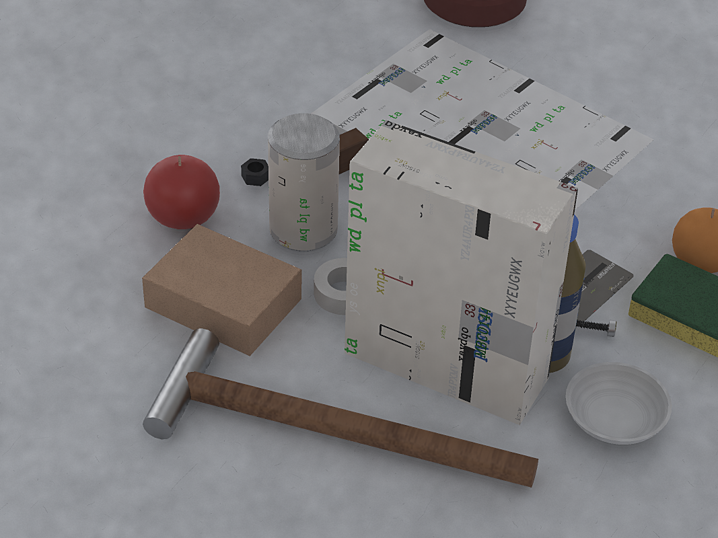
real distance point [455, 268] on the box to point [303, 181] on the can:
0.23m.
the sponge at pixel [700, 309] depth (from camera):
1.47m.
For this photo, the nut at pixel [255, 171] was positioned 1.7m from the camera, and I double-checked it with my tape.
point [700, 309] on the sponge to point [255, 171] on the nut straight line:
0.48m.
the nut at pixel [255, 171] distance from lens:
1.7m.
